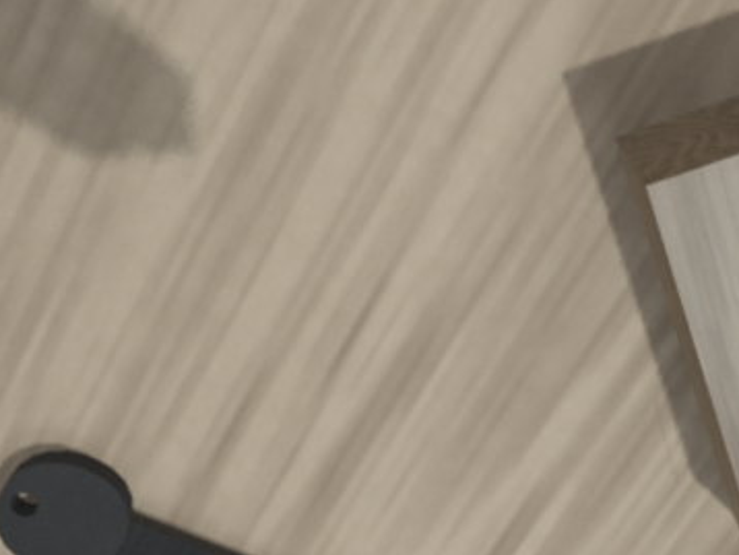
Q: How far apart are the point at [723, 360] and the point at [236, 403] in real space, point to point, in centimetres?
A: ~7 cm
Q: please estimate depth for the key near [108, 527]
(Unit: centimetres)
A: ~16.8 cm
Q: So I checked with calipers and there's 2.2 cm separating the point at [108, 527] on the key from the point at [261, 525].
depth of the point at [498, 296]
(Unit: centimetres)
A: ~15.4 cm
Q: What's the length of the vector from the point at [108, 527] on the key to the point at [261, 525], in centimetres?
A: 2.2 cm
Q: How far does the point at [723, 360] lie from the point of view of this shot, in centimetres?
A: ~13.3 cm
